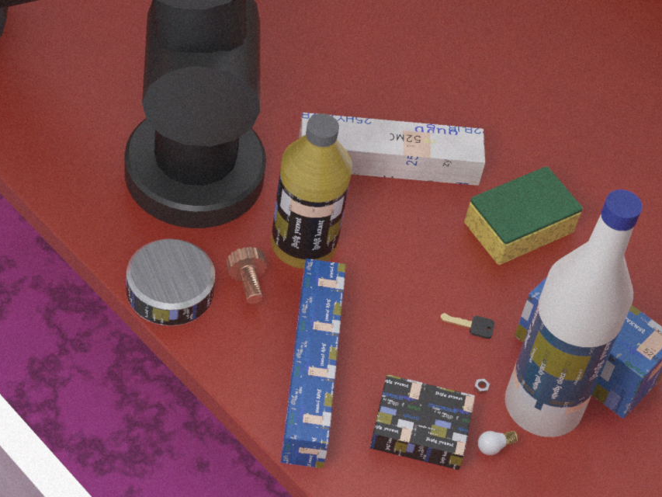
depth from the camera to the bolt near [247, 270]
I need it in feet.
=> 5.2 feet
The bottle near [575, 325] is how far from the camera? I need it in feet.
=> 4.6 feet
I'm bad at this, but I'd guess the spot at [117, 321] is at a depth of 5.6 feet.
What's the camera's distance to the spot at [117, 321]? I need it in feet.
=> 8 feet
